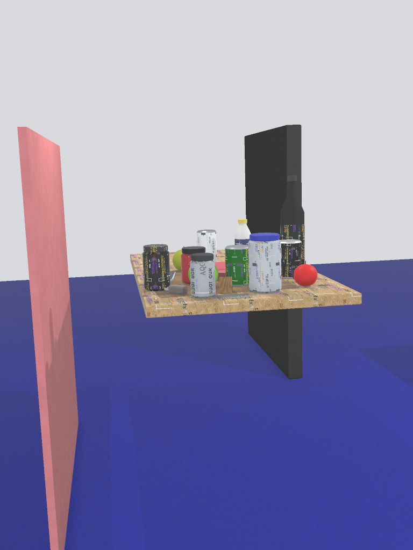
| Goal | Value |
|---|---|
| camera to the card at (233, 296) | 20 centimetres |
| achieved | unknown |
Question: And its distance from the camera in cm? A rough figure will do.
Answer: 162

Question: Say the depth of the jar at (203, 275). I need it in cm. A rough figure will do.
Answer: 158

